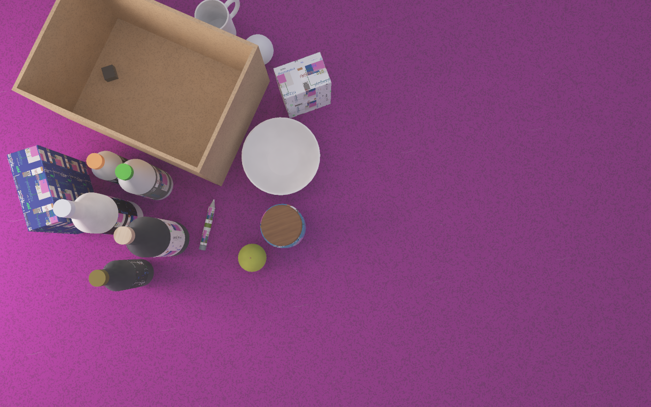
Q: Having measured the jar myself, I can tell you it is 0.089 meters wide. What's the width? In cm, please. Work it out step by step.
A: Real span = 8.9 cm (given)
So the width is 8.9 cm.
